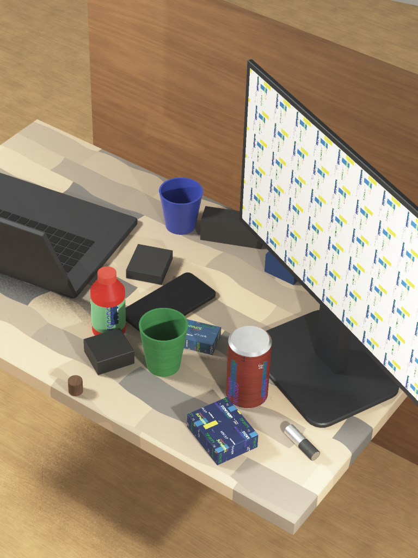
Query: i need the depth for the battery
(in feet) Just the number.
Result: 6.5
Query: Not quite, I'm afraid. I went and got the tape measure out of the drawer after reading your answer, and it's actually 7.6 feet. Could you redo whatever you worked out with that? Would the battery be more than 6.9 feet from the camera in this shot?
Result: yes
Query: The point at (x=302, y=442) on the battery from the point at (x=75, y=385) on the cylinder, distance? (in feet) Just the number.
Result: 1.4
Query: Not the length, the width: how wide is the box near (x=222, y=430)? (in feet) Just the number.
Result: 0.3
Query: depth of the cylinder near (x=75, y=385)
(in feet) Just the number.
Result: 7.8
